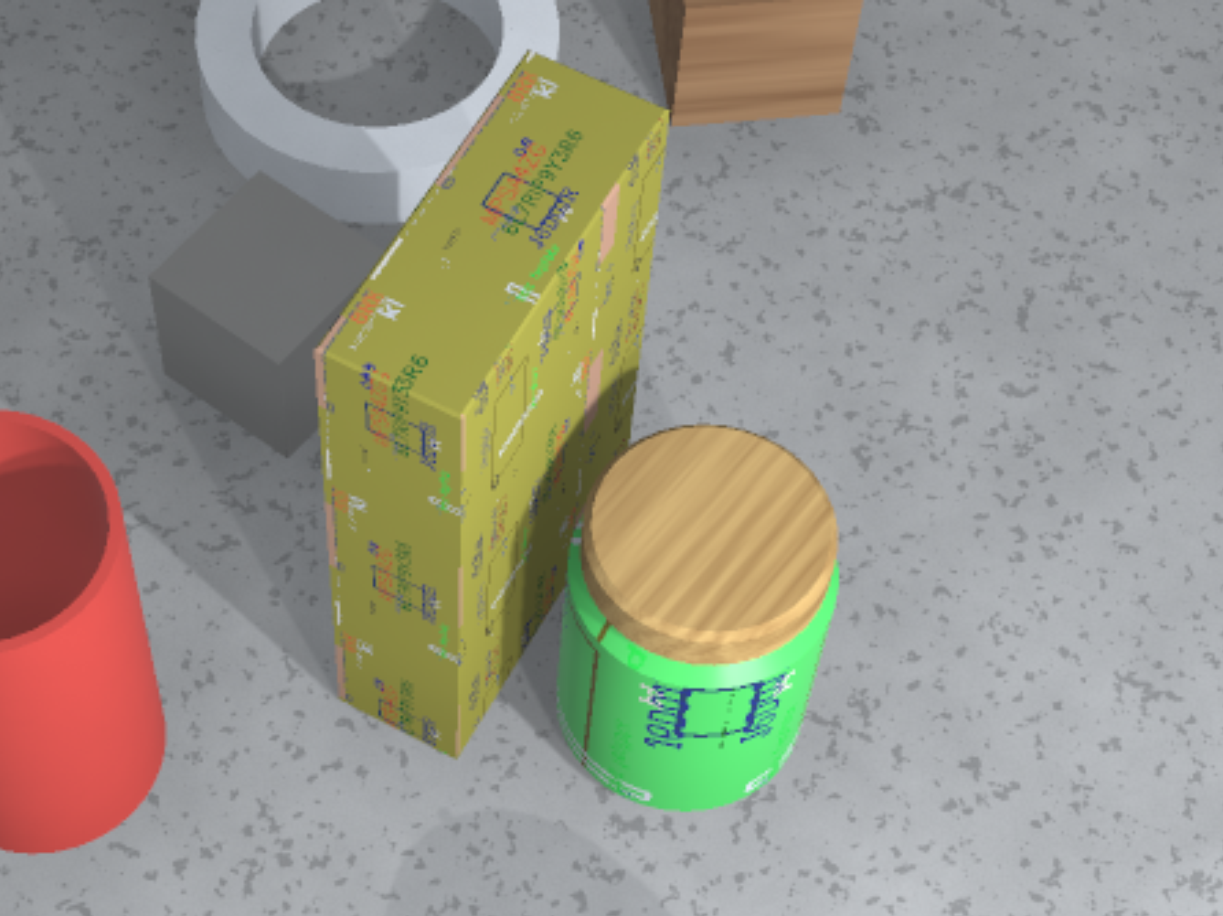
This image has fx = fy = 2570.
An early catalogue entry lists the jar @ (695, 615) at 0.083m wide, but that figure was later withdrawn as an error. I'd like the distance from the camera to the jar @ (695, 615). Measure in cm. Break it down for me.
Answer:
Physical size ≈ 6.3 cm
Edges: (566, 591), (824, 643)
Size in the image = √((824 − 566)² + (643 − 591)²) = 263 px
Distance = focal length × physical size / size in the image = 2570 × 6.3 / 263 = 61.6 cm
